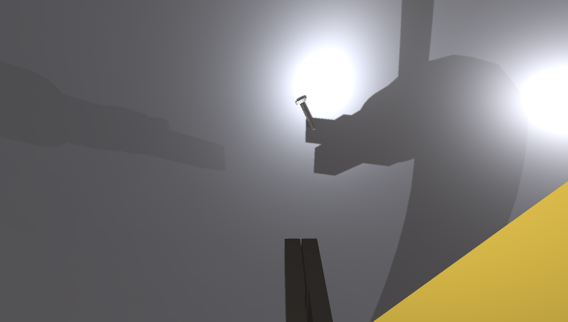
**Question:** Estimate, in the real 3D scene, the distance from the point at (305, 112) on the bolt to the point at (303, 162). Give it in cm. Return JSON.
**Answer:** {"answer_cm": 3.9}

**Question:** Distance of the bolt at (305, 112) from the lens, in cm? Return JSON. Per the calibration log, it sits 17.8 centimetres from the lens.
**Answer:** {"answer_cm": 17.8}

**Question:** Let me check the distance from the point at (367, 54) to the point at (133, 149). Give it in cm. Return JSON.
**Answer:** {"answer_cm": 19.6}

